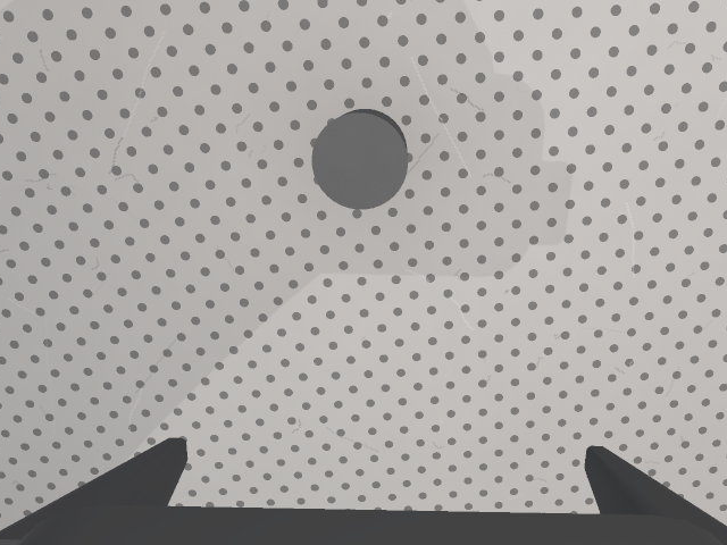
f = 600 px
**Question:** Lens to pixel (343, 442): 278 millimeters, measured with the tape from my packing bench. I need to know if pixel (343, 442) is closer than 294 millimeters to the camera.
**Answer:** yes

